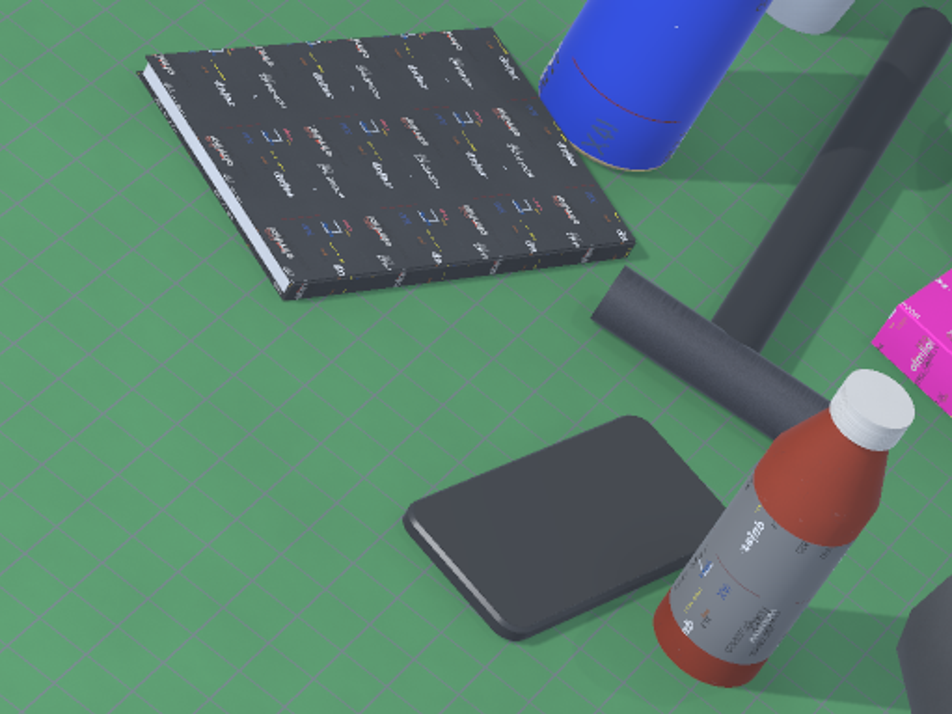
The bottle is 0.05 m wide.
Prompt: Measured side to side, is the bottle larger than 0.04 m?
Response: Yes

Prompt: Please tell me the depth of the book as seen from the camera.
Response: 2.24 m

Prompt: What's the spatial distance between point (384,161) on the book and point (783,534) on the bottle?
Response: 0.29 m

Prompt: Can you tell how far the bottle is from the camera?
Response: 2.09 m

